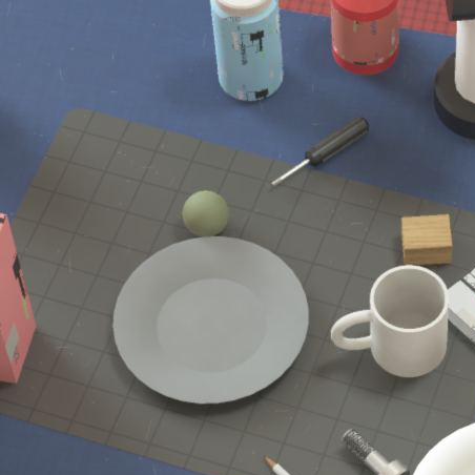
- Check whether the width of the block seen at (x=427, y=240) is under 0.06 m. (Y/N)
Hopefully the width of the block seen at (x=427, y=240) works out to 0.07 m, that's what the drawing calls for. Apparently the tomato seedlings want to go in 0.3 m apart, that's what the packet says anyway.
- Y.
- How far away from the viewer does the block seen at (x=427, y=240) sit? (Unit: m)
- 1.95 m.
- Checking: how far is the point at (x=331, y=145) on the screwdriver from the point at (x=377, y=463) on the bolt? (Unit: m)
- 0.34 m.
